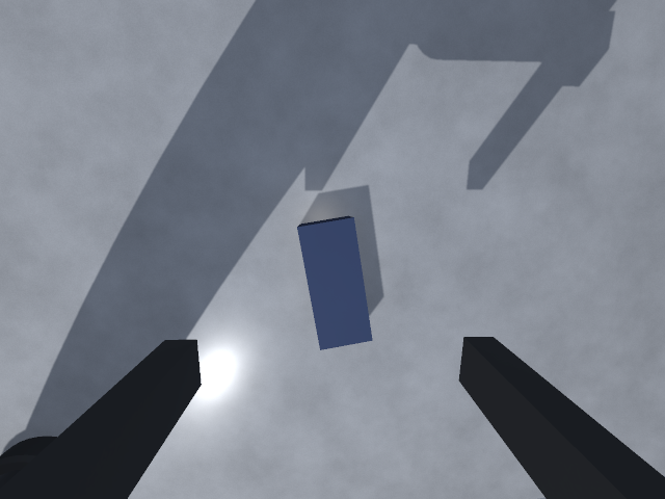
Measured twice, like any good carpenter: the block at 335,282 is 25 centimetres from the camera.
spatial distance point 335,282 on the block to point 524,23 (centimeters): 31
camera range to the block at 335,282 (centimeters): 25
